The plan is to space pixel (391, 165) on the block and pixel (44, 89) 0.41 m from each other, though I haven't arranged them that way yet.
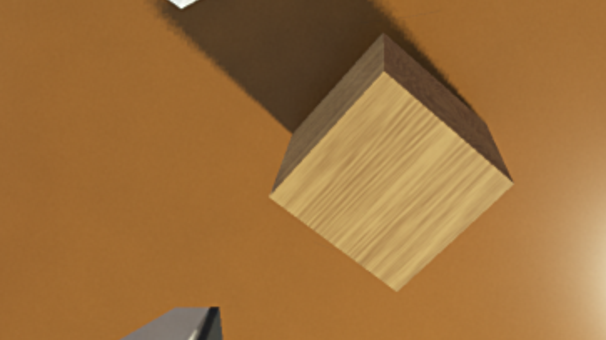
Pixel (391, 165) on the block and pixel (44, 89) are 0.16 m apart.
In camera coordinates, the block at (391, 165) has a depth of 0.2 m.
